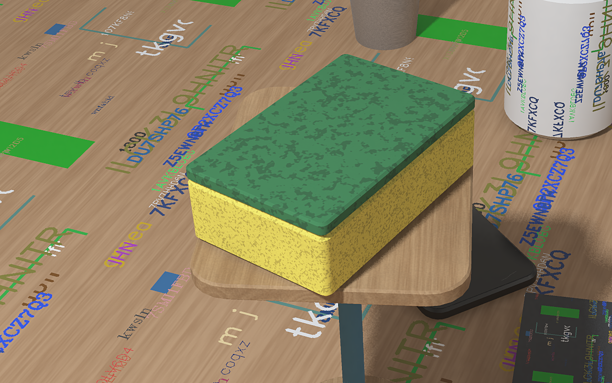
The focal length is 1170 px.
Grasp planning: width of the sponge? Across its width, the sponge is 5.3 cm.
No need to estimate: it's 5.3 cm.

